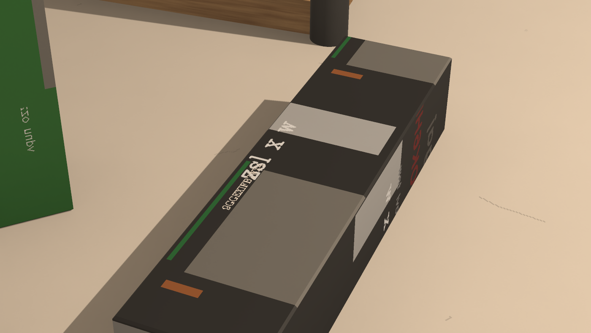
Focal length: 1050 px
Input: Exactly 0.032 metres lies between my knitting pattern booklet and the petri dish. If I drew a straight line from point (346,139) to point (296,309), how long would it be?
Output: Roughly 0.092 metres in a straight line.
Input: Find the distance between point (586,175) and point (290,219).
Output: ~0.149 metres
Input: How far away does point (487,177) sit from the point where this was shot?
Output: I'd estimate 0.429 metres.
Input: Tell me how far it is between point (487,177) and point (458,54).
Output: Around 0.103 metres, point to point.
